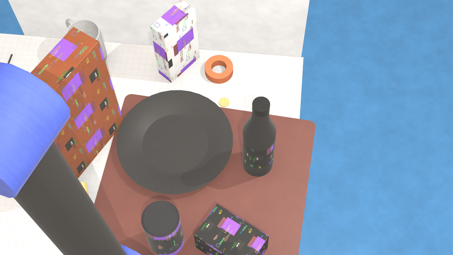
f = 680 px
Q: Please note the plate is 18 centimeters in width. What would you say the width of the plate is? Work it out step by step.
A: Physical size = 18.0 cm, as given
Answer: 18.0 cm
